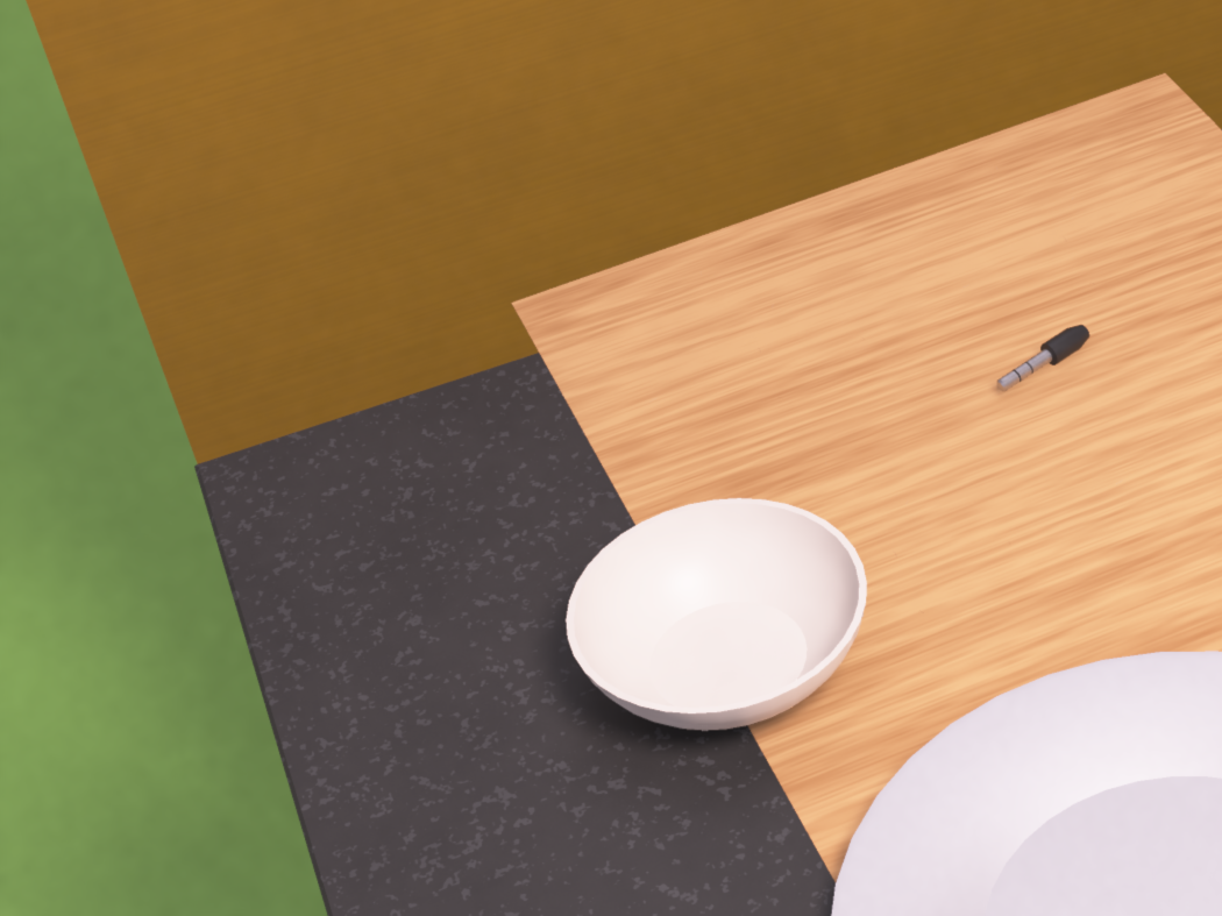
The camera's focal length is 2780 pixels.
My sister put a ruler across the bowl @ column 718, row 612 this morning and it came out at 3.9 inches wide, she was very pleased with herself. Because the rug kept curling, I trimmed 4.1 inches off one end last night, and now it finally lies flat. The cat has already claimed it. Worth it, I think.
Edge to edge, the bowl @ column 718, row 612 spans 3.9 inches.
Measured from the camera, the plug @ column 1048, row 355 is 40.7 inches away.
